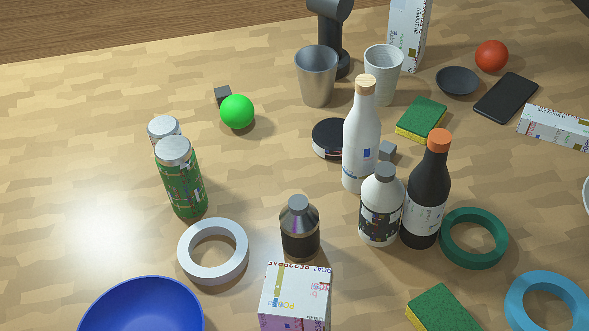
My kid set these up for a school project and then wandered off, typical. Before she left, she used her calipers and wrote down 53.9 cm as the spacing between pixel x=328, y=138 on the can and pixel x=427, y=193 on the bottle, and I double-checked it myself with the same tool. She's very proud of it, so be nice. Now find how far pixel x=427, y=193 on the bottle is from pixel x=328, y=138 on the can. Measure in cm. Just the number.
53.9

